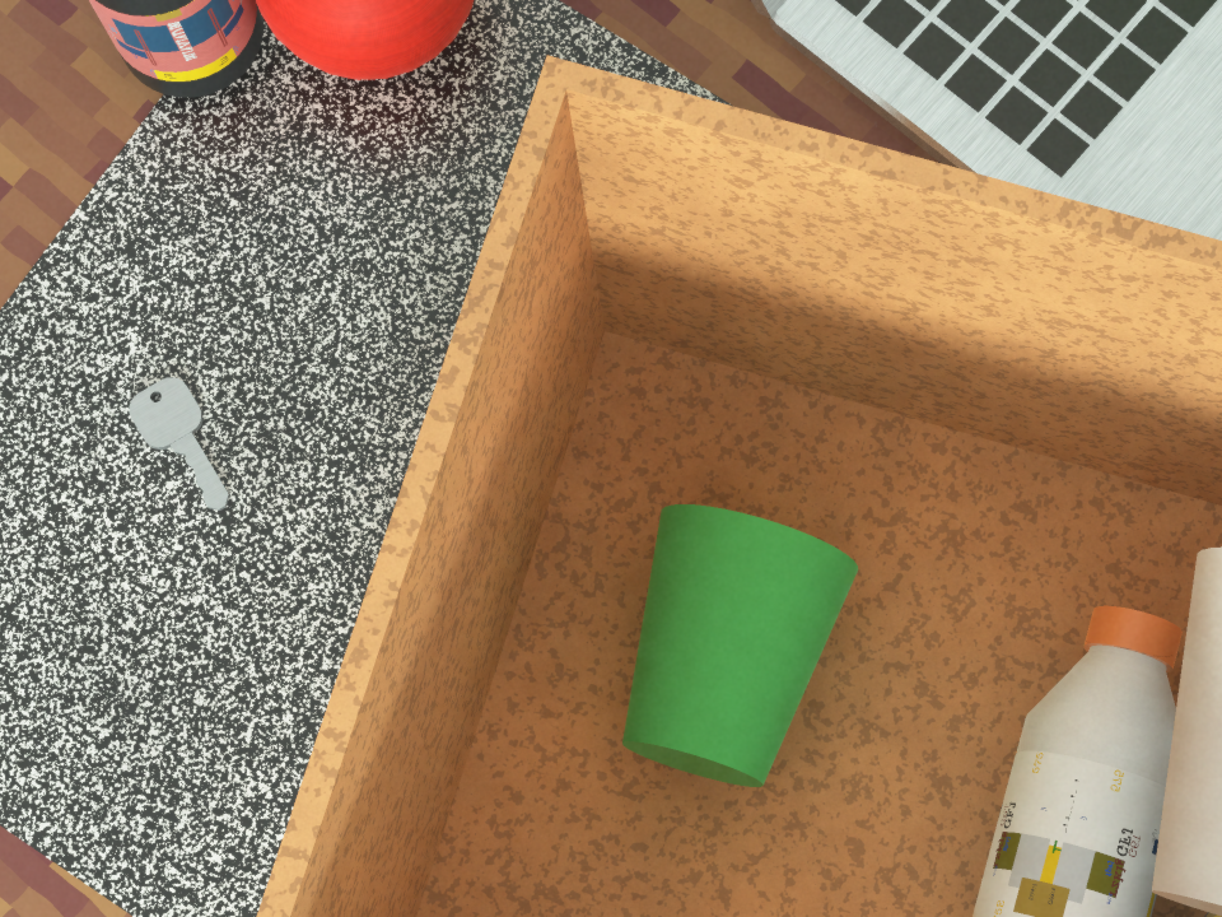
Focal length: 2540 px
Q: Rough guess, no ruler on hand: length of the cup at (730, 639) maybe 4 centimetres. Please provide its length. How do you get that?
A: Depth: about 81.3 cm
Edge pixels: (692, 773), (765, 520)
Size in the image = sqrt((765 - 692)^2 + (773 - 520)^2) = 263 px
Real size = depth * size in the image / focal length = 81.3 * 263 / 2540 = 8.4 cm
